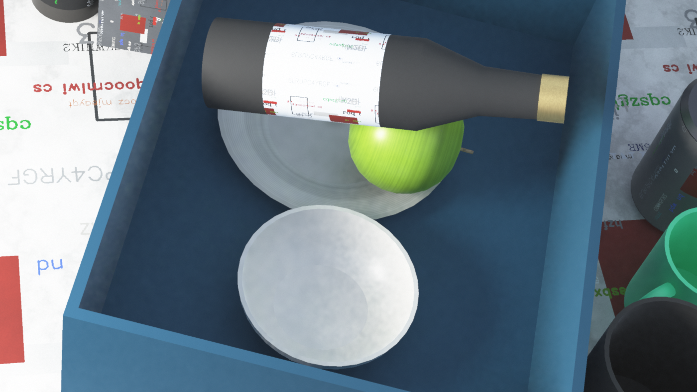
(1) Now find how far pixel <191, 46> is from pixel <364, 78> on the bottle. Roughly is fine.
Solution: 21 centimetres or so.
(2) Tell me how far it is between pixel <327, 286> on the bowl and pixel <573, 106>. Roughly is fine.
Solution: My estimate is 24 centimetres.
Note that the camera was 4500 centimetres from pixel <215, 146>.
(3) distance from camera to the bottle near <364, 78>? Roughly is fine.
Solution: Approximately 92 centimetres.
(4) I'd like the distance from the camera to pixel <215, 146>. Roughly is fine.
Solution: It looks closer to 104 centimetres, so I'd double-check that 4500 centimetres.
